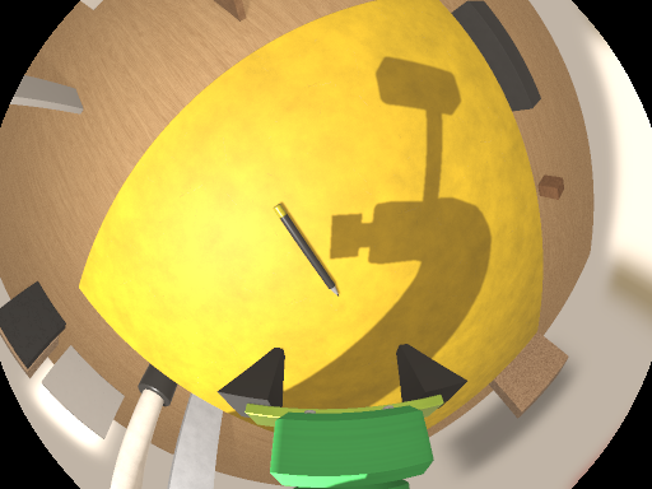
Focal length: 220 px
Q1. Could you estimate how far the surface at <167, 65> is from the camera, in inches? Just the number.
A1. 24.2

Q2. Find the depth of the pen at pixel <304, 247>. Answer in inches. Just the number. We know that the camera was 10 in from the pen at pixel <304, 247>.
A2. 10

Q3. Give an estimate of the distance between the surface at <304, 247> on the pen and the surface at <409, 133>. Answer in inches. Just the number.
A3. 7.9

